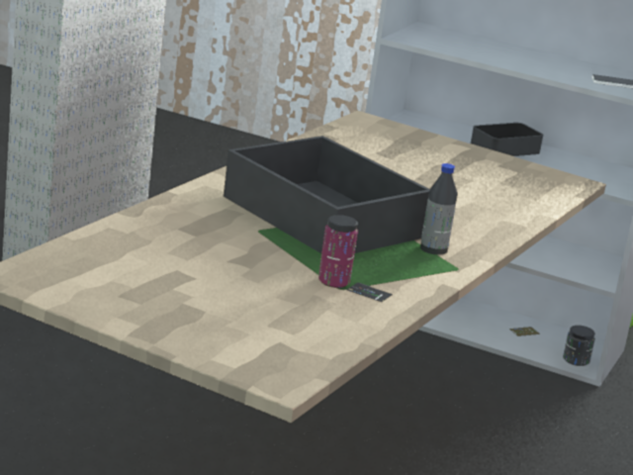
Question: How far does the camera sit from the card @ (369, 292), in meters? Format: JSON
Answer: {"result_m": 3.18}

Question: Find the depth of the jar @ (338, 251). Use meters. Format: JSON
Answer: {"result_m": 3.15}

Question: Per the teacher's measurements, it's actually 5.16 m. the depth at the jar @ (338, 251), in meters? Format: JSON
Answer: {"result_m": 5.16}

